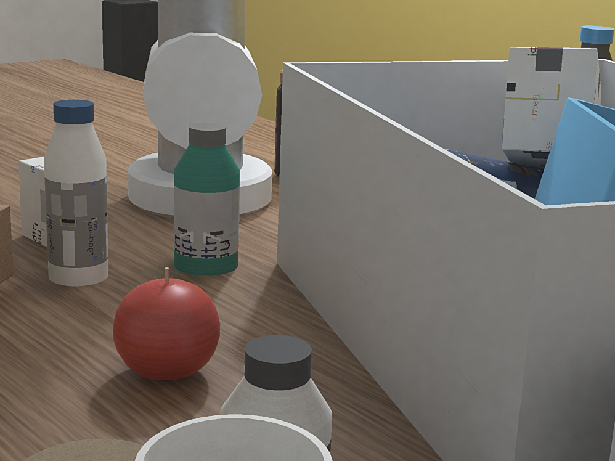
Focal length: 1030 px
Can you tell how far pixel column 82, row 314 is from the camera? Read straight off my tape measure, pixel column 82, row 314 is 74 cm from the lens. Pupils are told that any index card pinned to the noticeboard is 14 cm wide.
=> 74 cm.
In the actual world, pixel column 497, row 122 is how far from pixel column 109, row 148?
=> Approx. 51 cm.
